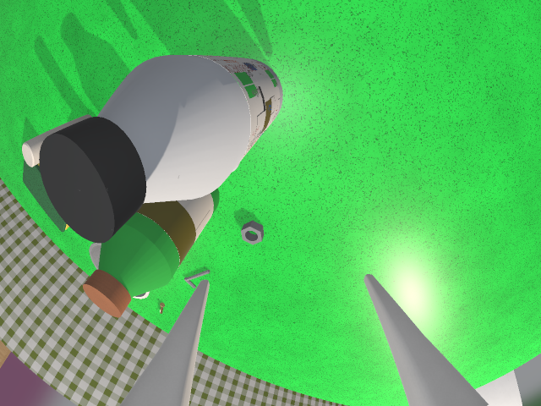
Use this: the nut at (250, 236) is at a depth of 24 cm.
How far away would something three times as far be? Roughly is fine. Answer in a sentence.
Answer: That comes to 72 cm.
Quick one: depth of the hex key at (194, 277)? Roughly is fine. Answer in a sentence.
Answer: The camera sees the hex key at (194, 277) at a depth of 30 cm.
